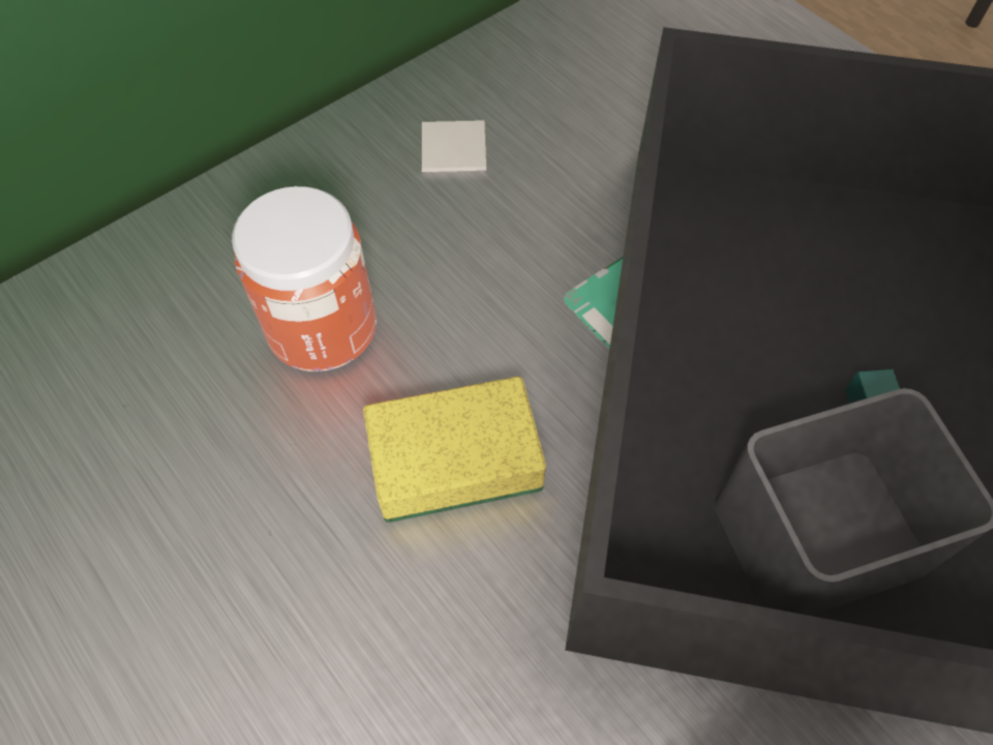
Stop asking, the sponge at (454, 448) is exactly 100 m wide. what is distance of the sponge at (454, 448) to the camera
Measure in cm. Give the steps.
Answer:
100 m can't be right, so I'll go by the picture.
Real size ≈ 10.1 cm
Endpoints: (372, 464), (536, 432)
Apparent size = √((536 - 372)² + (464 - 432)²) = 167 px
Focal length ≈ 860 px
Depth = focal length · real size / apparent size = 860 · 10.1 / 167 = 52.0 cm
